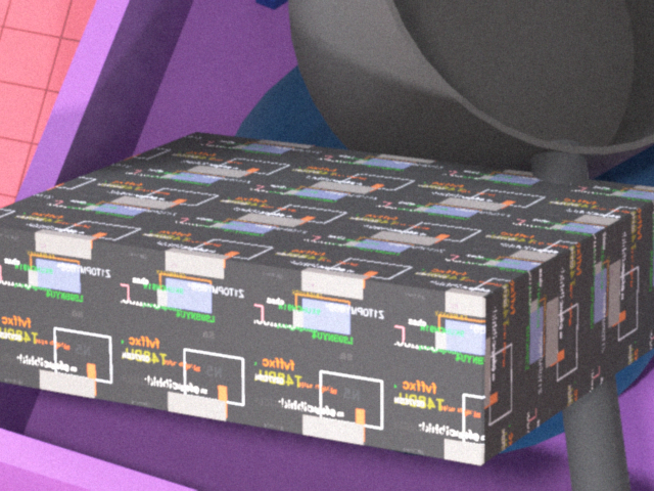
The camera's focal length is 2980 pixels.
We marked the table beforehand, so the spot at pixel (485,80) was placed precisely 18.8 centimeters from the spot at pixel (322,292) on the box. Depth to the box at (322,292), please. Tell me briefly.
It's 77.3 centimeters away.
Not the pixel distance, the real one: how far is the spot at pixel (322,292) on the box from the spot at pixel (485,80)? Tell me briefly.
You said it's 18.8 centimeters.
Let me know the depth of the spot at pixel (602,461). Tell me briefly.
82.5 centimeters from the camera.
